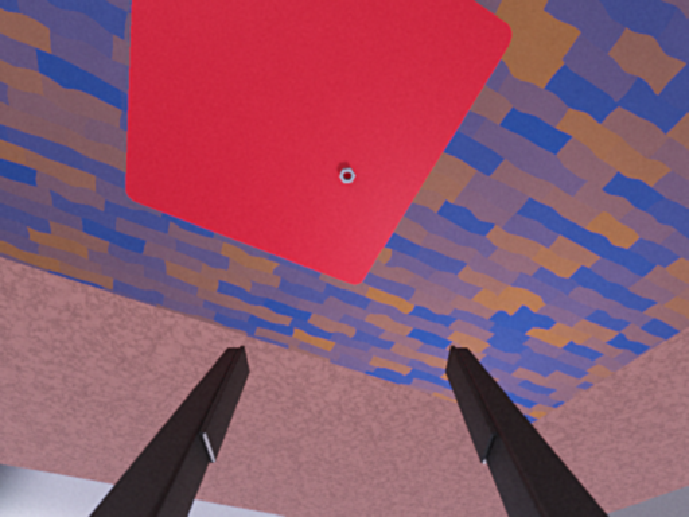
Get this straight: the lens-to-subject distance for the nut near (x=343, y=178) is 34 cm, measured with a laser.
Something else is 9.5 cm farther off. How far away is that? 43.5 cm
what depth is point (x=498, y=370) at 54 cm
